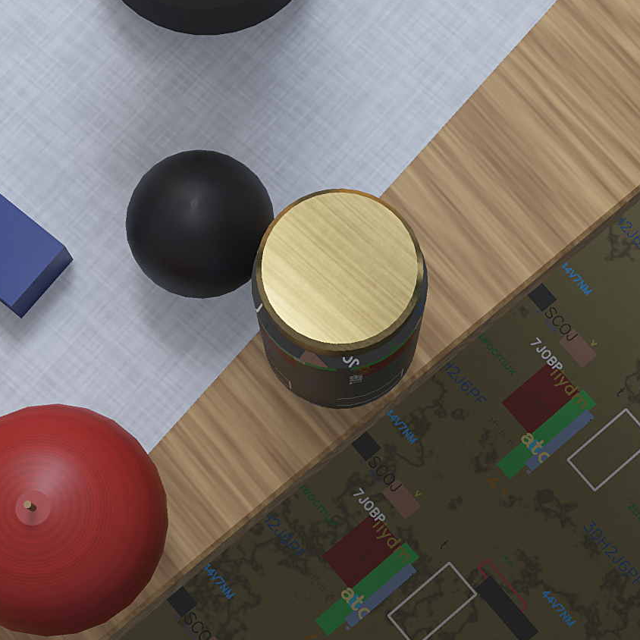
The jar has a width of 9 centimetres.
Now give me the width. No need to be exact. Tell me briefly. Width-wise, the jar comes in at 9 centimetres.
